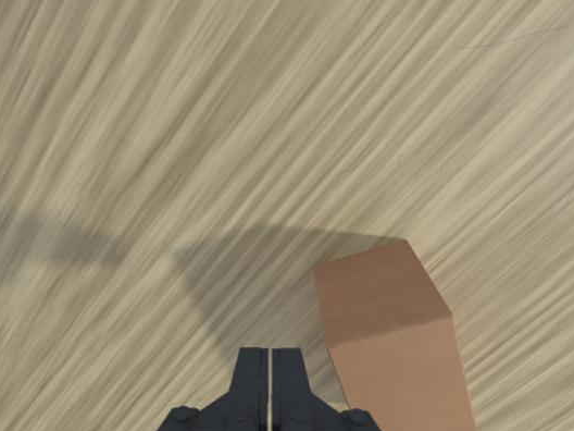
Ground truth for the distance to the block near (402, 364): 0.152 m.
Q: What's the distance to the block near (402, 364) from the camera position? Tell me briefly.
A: From what you told me, 0.152 m.
